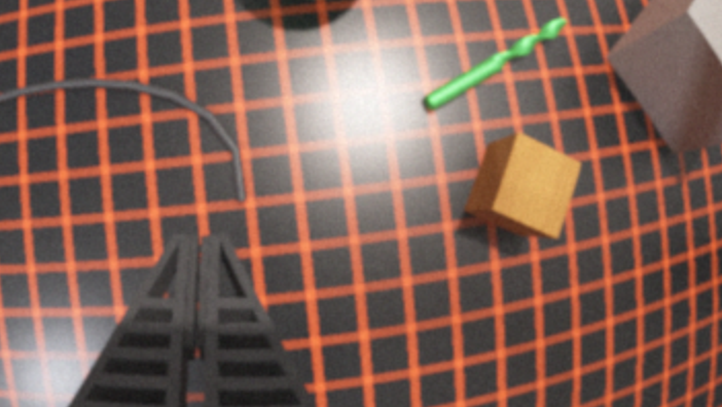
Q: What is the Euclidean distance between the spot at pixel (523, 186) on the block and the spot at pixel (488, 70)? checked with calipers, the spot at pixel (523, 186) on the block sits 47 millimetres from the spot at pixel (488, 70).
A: 47 millimetres
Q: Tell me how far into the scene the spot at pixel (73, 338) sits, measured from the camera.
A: ~157 millimetres
